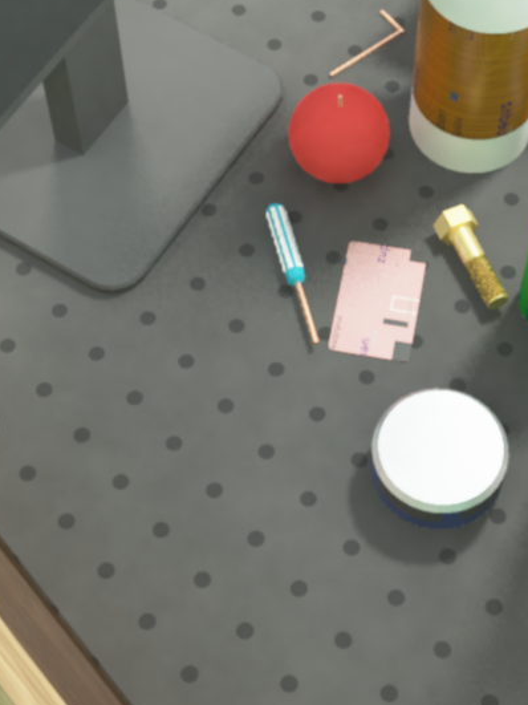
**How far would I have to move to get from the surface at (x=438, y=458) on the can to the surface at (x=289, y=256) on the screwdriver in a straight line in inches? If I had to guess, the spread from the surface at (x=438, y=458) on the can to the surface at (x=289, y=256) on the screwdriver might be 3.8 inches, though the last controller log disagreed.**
around 7.3 inches

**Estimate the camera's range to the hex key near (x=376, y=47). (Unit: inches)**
around 49 inches

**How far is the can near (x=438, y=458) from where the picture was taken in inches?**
around 41.4 inches

